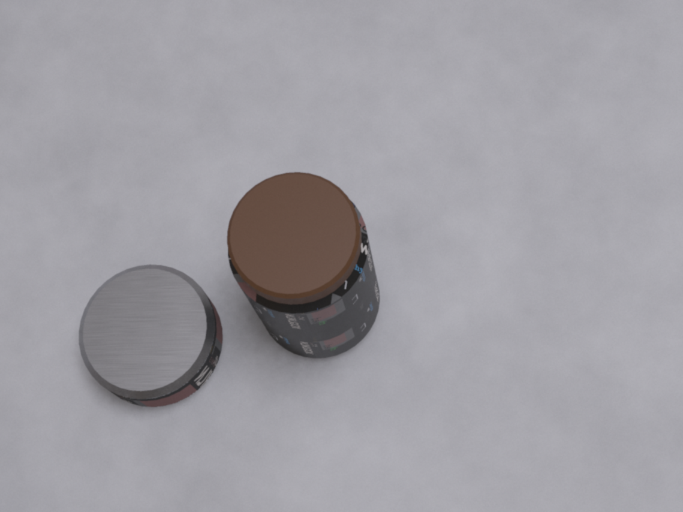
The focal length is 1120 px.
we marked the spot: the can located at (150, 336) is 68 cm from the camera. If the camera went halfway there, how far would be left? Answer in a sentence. Going by the figure you gave, it's 34 cm.
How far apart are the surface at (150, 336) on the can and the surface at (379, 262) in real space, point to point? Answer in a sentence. I get 15.2 cm.
